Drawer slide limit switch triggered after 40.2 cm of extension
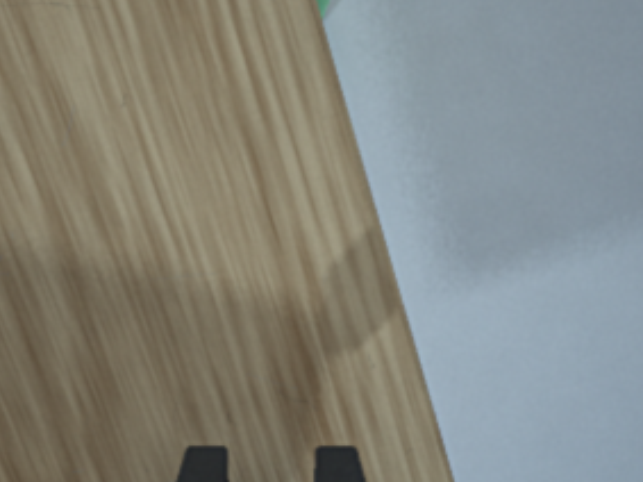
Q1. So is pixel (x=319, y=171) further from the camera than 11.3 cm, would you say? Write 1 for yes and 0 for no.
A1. 1

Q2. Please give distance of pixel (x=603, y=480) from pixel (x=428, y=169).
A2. 67.2 cm

